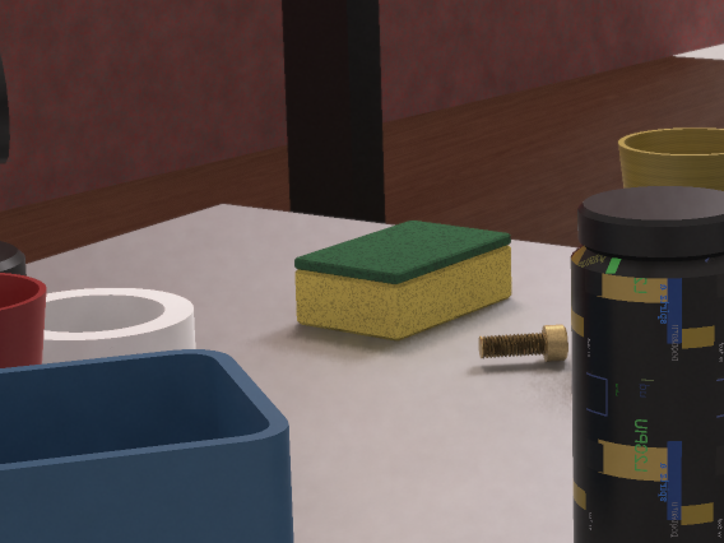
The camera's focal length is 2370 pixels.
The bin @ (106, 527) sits 80.9cm from the camera.
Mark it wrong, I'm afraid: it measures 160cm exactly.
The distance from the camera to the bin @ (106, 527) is 160cm.
